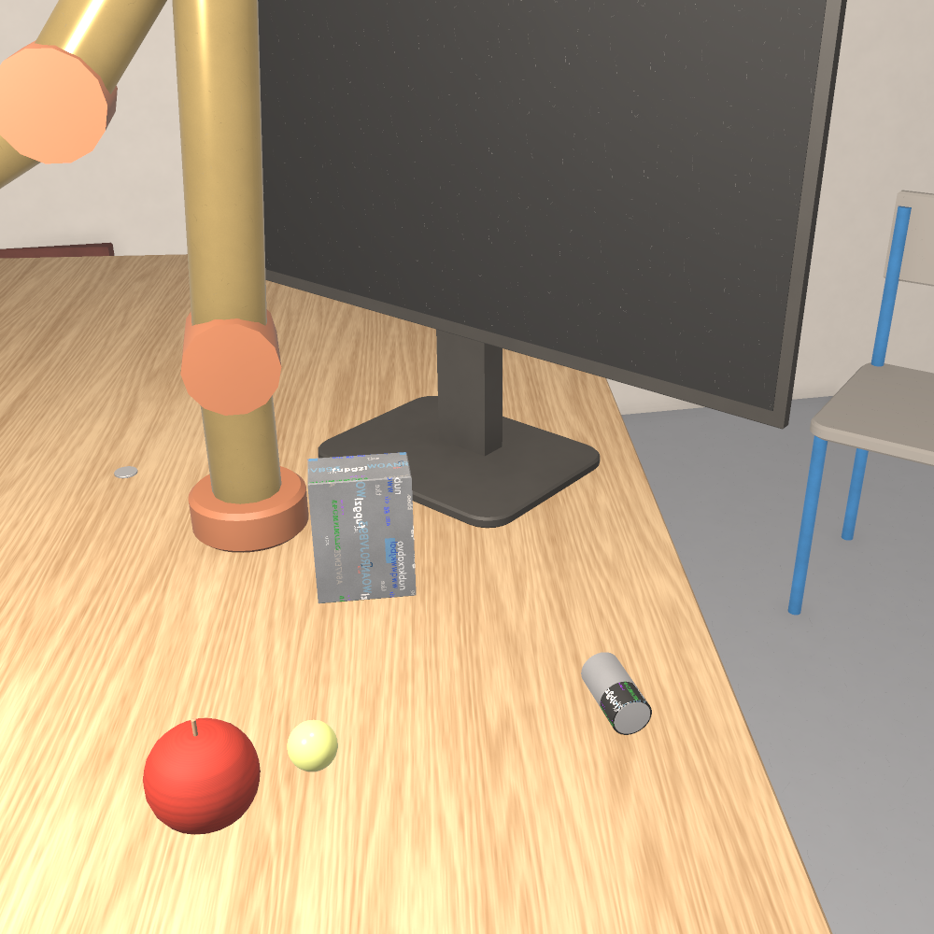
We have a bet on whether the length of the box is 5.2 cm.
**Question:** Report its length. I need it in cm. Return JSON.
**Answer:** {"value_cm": 10.6}

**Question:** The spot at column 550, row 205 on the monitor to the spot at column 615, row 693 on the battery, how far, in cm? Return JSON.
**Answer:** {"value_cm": 37}

